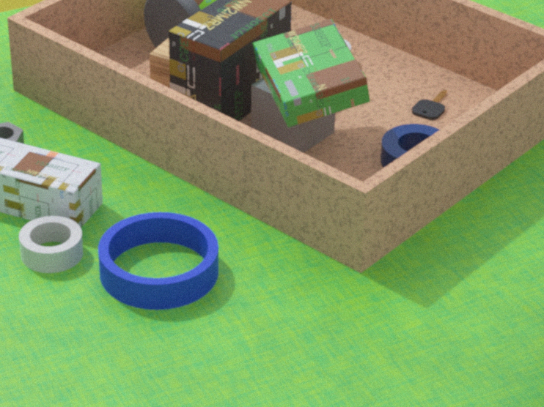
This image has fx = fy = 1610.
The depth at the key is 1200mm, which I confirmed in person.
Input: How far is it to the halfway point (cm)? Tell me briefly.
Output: That comes to 60 cm.
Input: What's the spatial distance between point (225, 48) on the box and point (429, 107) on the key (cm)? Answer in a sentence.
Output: The direct distance between point (225, 48) on the box and point (429, 107) on the key works out to 16.9 cm.
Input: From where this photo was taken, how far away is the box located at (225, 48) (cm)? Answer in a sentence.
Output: The z-distance from the camera to the box located at (225, 48) is 113.9 cm.
